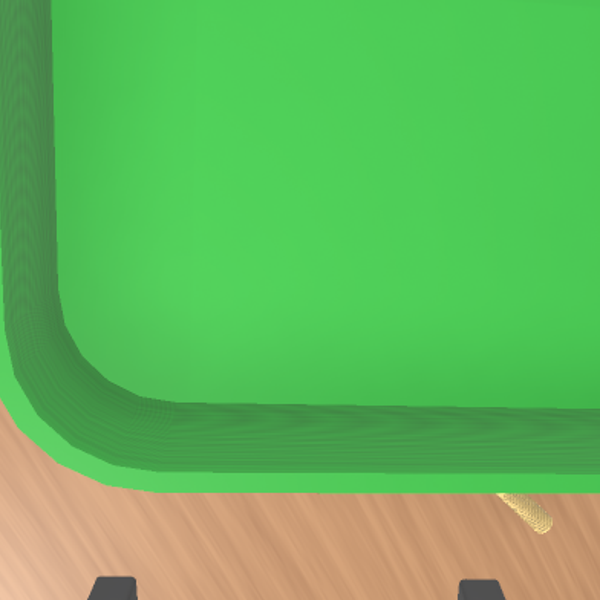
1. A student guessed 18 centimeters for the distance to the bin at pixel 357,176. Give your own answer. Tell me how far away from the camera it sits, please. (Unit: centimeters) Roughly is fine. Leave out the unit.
22
